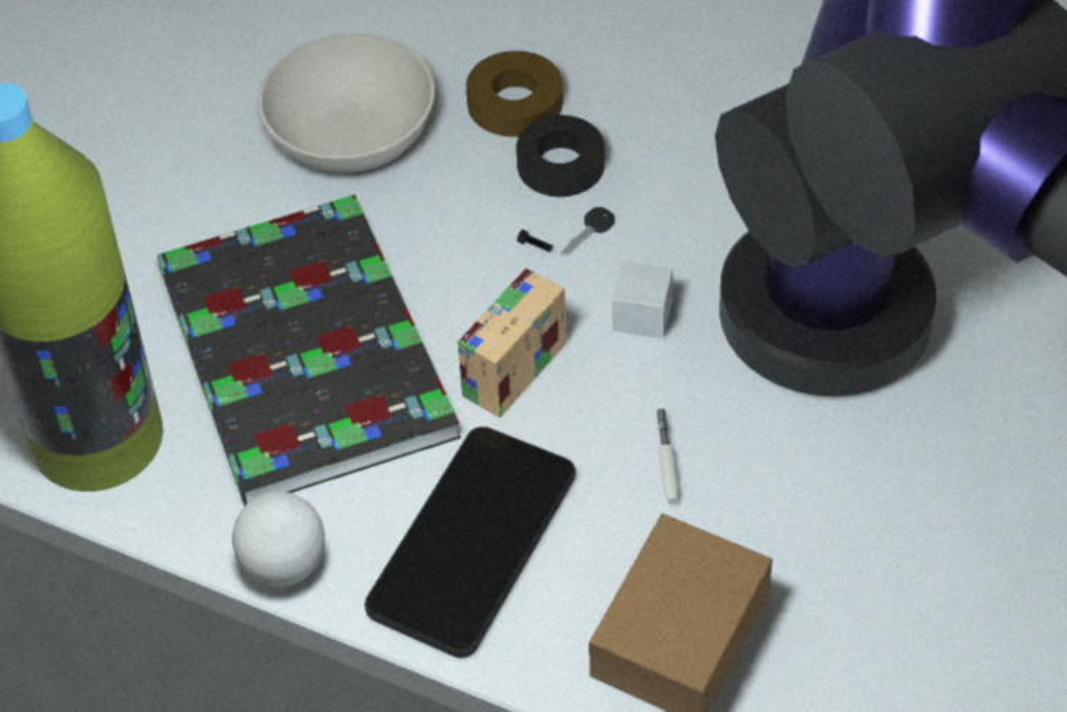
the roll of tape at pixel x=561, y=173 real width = 0.06 m
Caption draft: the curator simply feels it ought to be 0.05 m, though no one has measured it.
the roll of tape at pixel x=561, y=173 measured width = 0.06 m
